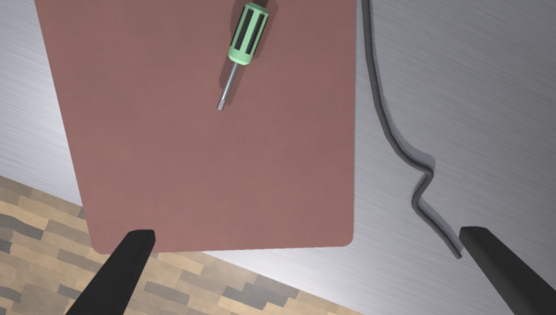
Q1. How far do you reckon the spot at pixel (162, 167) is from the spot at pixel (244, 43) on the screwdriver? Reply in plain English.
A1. The direct distance between the spot at pixel (244, 43) on the screwdriver and the spot at pixel (162, 167) works out to 14.4 centimetres.

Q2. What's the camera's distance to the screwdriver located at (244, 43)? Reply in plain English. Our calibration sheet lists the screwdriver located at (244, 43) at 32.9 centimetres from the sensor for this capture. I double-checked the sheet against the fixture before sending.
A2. The camera is separated from the screwdriver located at (244, 43) by 32.9 centimetres.

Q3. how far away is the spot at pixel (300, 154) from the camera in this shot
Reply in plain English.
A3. The distance from the camera to the spot at pixel (300, 154) is 38.1 centimetres.

